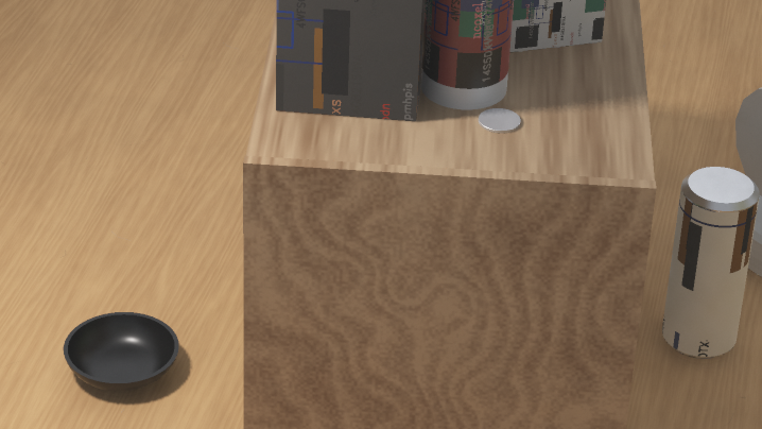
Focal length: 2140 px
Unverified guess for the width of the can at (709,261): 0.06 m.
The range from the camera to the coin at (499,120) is 1.3 m.
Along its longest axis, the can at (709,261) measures 0.14 m.
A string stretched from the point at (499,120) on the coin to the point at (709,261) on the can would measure 0.25 m.
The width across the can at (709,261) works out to 0.05 m.
